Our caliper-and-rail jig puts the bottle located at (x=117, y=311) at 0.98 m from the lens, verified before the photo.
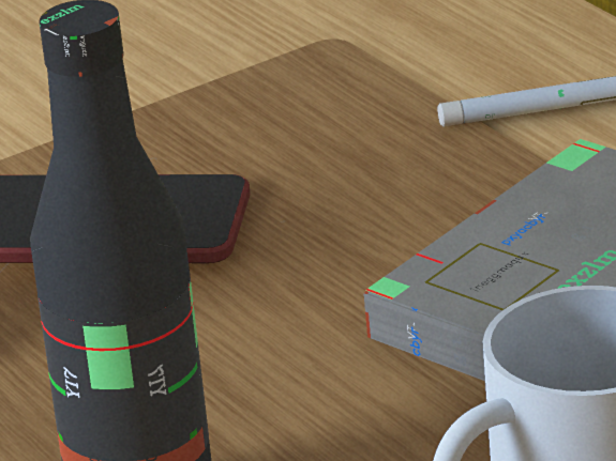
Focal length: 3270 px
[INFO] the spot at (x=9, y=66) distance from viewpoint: 1.34 m
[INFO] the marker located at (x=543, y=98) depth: 1.26 m
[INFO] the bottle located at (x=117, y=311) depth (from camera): 0.98 m
